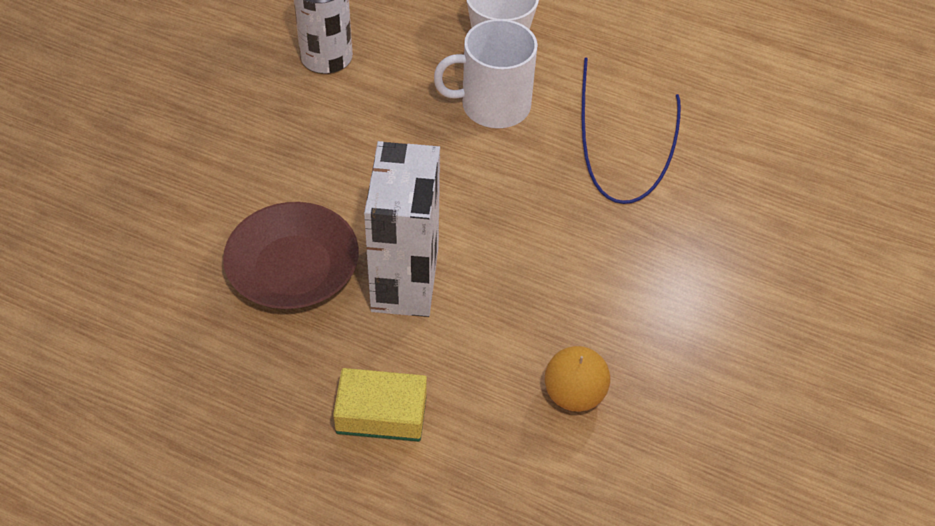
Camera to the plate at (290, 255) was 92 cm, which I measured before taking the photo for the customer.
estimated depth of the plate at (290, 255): 92 cm.
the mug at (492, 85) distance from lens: 97 cm.
